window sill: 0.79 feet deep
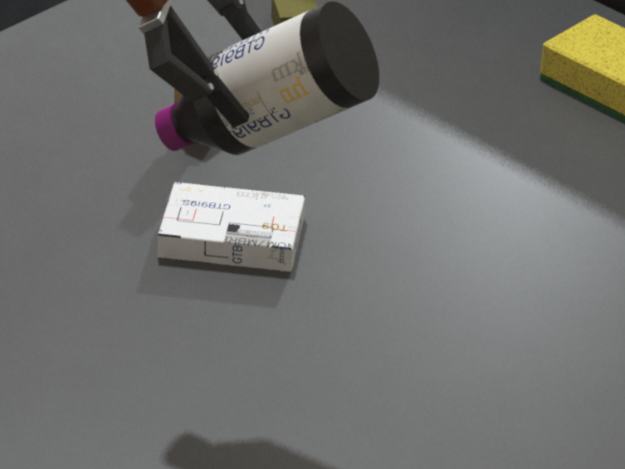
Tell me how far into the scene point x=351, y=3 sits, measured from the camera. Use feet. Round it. 8 feet
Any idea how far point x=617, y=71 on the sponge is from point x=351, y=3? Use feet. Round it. 1 foot
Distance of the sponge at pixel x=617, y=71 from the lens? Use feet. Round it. 7 feet
